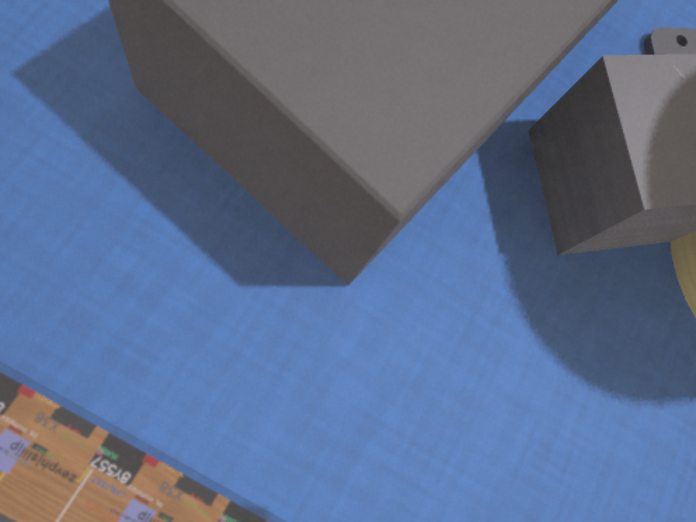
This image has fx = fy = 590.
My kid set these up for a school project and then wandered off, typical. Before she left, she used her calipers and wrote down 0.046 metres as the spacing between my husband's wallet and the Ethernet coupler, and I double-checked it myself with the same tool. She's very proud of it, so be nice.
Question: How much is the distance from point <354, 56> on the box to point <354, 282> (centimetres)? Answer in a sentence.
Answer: From point <354, 56> on the box to point <354, 282> it is 5.8 centimeters.

